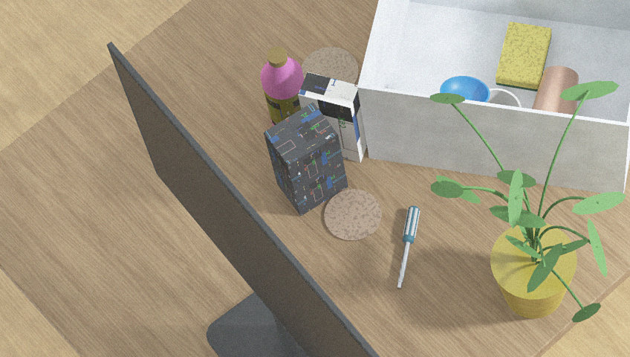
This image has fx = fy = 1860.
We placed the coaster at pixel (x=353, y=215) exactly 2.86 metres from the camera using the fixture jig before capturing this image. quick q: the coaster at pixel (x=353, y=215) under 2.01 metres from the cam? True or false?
False.
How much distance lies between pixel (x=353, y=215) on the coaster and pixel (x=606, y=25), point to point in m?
Around 0.52 metres.
